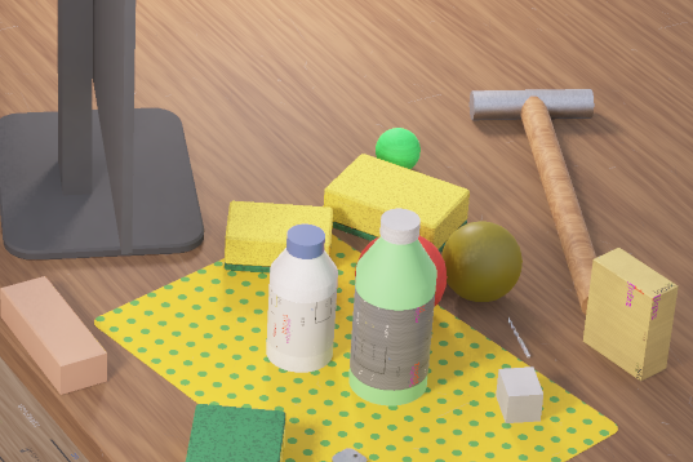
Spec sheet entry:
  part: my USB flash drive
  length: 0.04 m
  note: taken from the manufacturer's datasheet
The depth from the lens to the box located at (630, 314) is 2.24 m.
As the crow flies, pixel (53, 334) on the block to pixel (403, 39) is 0.61 m.
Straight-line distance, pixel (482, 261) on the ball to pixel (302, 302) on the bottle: 0.17 m.
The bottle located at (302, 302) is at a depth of 2.21 m.
